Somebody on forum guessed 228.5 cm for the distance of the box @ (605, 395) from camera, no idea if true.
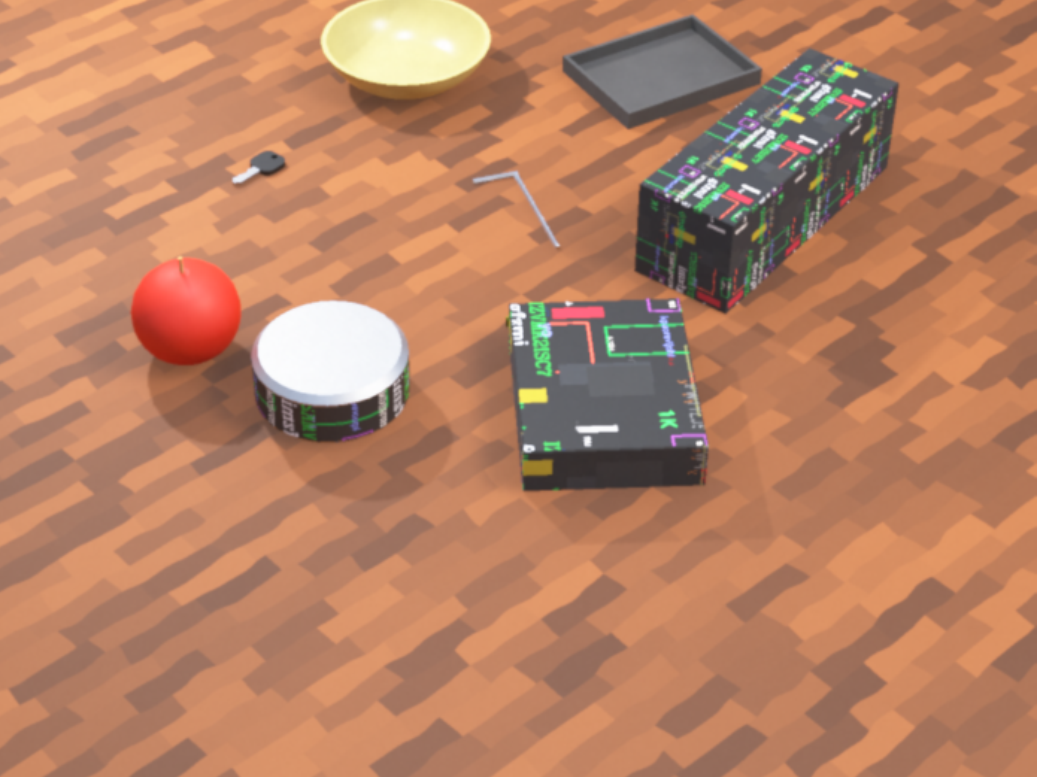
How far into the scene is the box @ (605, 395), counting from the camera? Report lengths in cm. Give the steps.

True size ≈ 9.7 cm
Endpoints: (514, 397), (697, 391)
Apparent size = sqrt((697 - 514)^2 + (397 - 391)^2) = 183 px
Focal length ≈ 2070 px
Distance from the camera = focal length * true size / apparent size = 2070 * 9.7 / 183 = 109.7 cm
